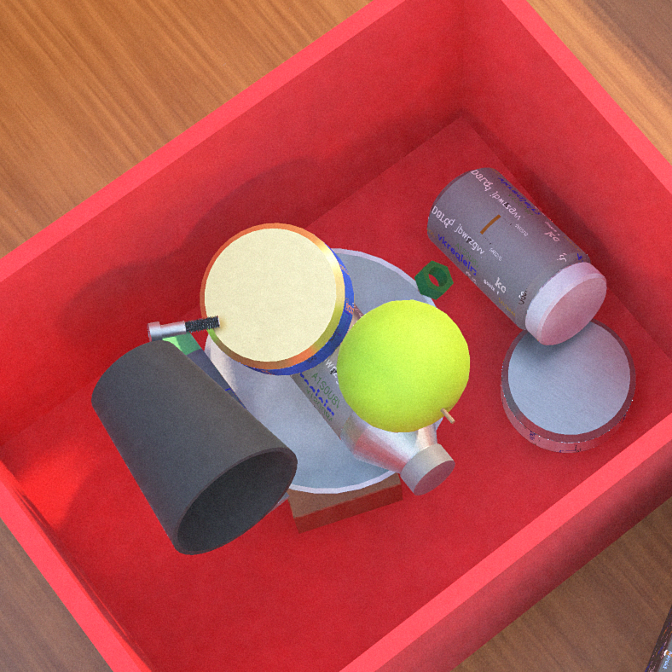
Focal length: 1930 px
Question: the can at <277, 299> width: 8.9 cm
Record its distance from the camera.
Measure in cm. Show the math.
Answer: Real span = 8.9 cm (given)
Edge pixels: (209, 262), (345, 336)
Span in pixels = sqrt((345 - 209)^2 + (336 - 262)^2) = 155 px
Depth = focal length * real span / span in pixels = 1930 * 8.9 / 155 = 110.8 cm
